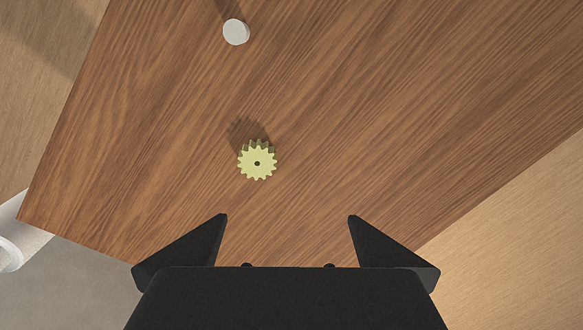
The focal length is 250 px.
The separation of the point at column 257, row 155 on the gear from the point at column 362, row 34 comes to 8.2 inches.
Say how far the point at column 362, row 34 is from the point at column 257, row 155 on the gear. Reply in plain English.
Straight line: 8.2 inches.
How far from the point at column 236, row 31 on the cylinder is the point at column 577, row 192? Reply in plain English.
I get 88.6 inches.
